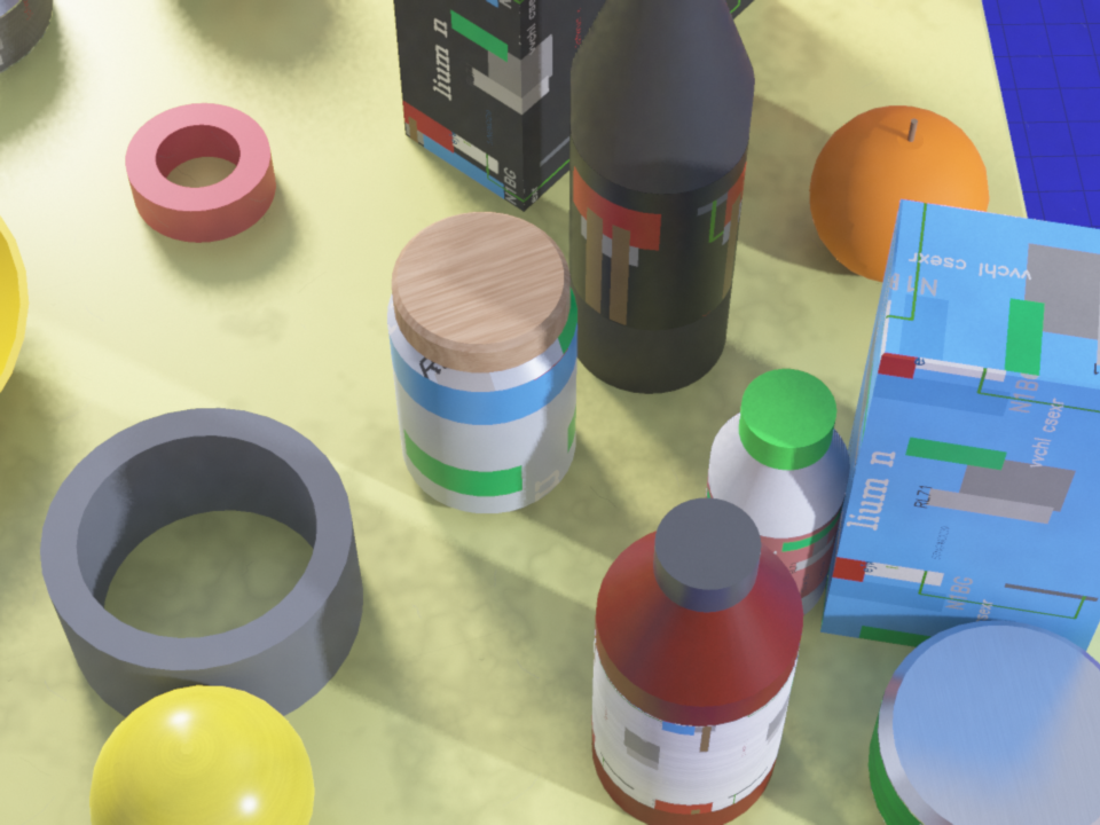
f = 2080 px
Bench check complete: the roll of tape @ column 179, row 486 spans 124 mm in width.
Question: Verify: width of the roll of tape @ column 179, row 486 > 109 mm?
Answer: yes

